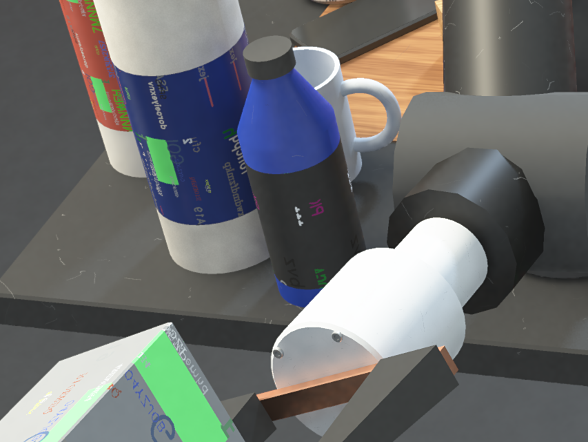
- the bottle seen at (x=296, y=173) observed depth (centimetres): 119
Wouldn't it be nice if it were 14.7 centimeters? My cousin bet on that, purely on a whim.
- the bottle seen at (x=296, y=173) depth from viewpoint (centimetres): 119
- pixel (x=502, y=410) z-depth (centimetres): 256.4
